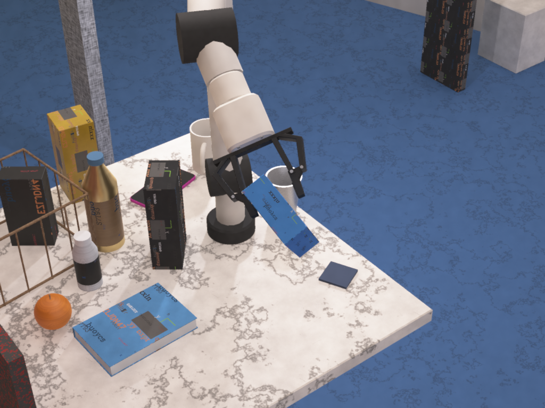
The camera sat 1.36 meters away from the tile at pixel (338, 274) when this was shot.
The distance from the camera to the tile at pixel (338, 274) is 1.36 meters.
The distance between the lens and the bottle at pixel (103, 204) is 1.36 meters.
